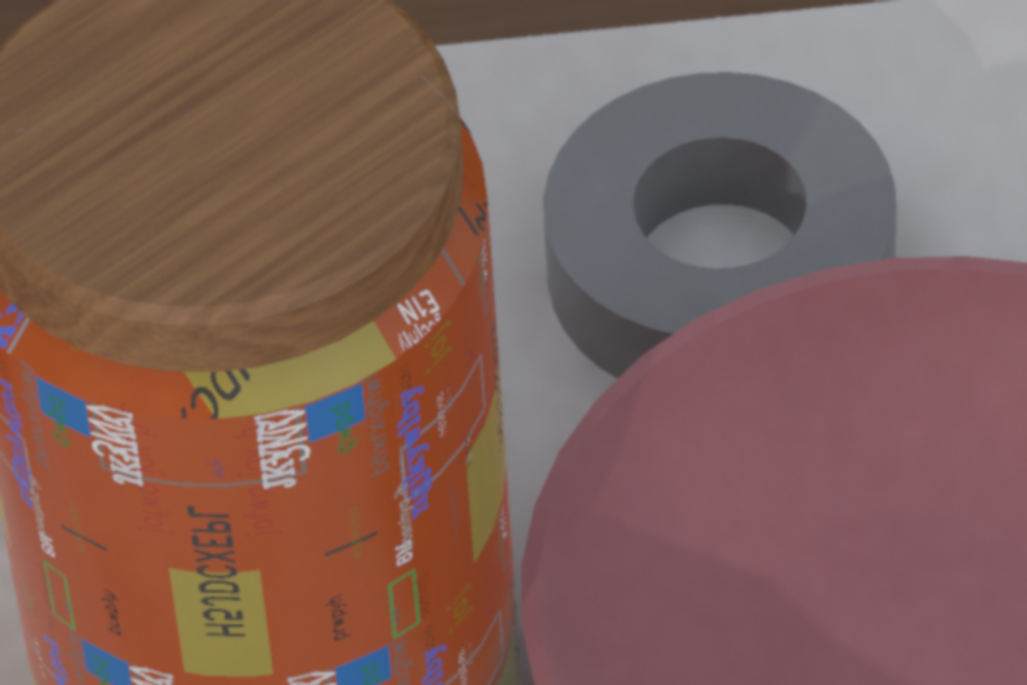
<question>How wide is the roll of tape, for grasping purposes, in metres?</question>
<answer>0.066 m</answer>
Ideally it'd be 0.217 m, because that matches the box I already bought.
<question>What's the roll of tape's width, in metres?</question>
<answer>0.066 m</answer>
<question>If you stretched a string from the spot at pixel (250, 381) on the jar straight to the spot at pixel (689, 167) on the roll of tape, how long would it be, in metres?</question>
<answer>0.207 m</answer>
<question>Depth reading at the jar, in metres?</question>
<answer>0.825 m</answer>
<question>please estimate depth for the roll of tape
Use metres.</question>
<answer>1.016 m</answer>
